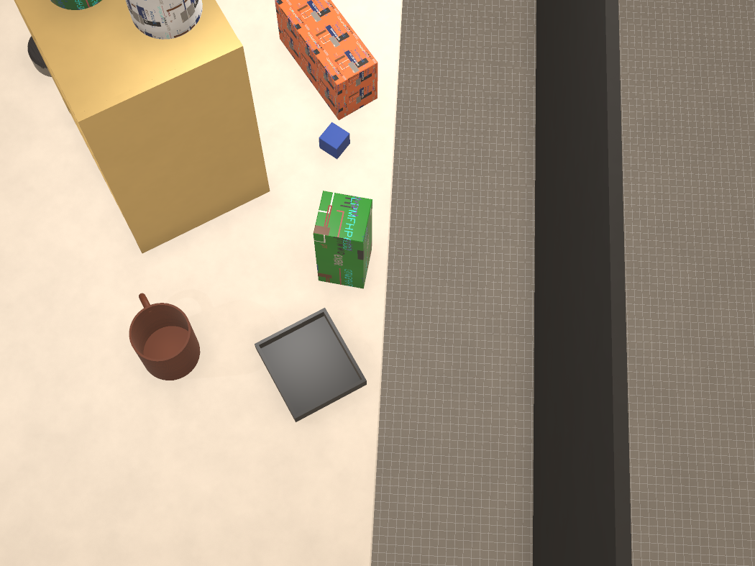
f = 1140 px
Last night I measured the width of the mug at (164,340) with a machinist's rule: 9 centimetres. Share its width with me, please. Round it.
9 centimetres, going by the figure you gave.
